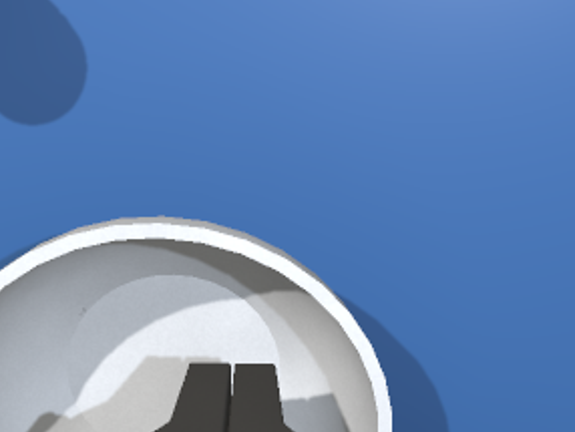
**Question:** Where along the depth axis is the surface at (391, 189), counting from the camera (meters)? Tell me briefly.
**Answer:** The camera is 0.2 metres from the surface at (391, 189).

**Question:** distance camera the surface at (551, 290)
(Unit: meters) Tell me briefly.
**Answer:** Around 0.209 metres.

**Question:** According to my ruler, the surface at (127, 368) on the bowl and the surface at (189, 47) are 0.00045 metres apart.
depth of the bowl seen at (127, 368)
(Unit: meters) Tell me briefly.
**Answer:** It's about 0.206 metres away.

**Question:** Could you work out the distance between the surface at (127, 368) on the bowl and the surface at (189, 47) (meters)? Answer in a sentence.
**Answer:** I think there's been a mix-up: it looks like 0.08 metres, not 0.00045 metres.

